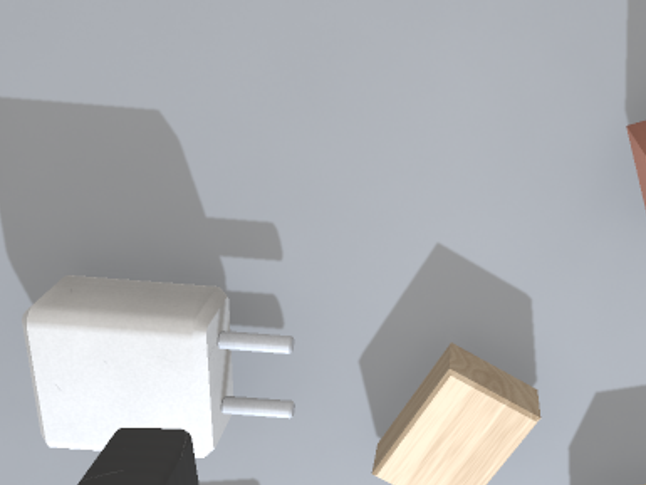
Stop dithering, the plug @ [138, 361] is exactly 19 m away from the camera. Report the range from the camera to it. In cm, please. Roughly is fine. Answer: It looks closer to 19 centimetres, so I'd double-check that 19 m.
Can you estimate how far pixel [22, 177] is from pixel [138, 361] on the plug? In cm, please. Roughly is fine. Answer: 5 centimetres
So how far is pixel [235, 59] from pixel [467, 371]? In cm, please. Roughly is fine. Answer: 9 centimetres
